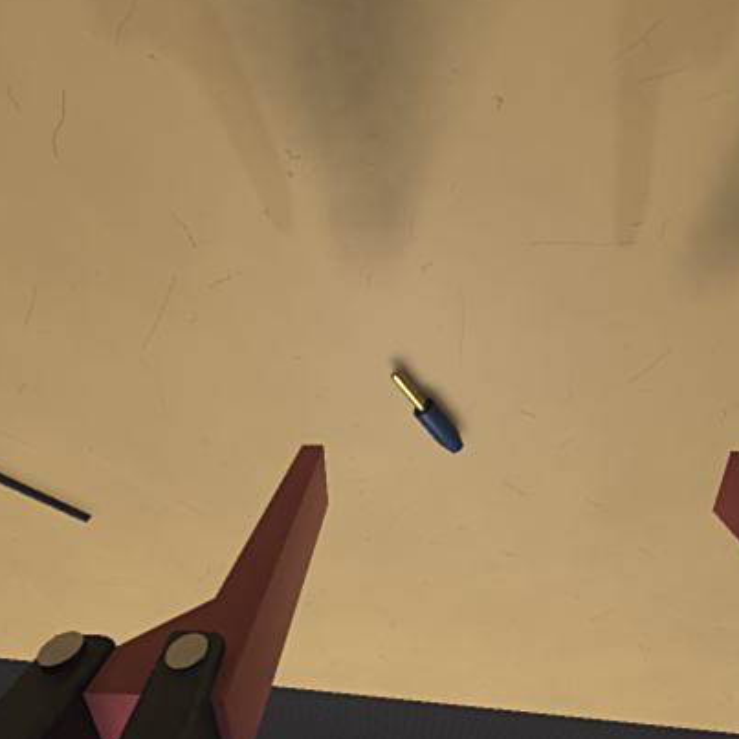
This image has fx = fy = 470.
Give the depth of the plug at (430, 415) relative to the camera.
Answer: Approx. 6.5in.
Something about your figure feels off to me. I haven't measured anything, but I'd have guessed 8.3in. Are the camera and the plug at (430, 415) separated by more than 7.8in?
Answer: No.
